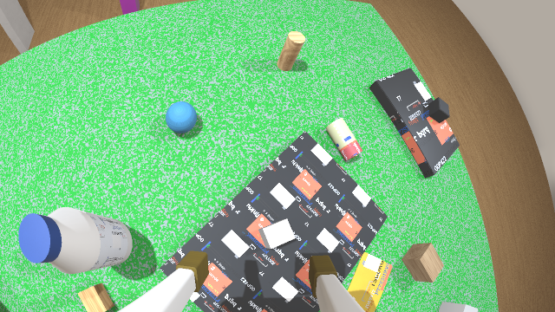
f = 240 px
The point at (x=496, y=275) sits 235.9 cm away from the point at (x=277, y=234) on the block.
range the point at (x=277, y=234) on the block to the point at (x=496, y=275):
235.9 cm
